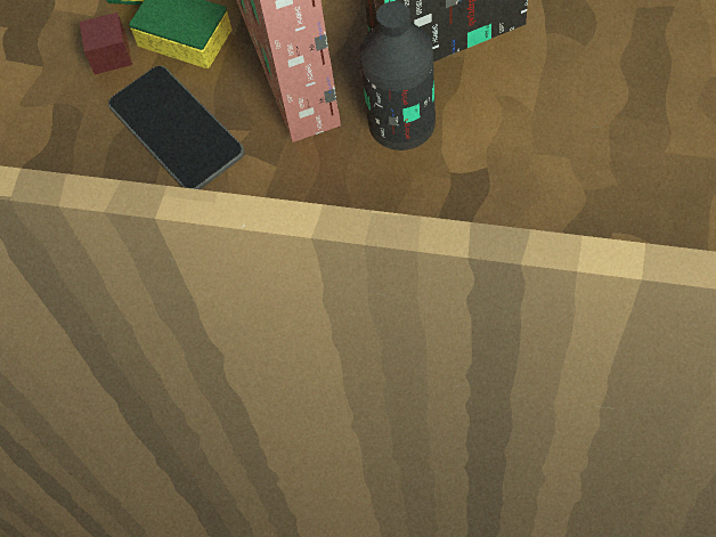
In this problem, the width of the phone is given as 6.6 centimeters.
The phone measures 6.6 centimeters across.
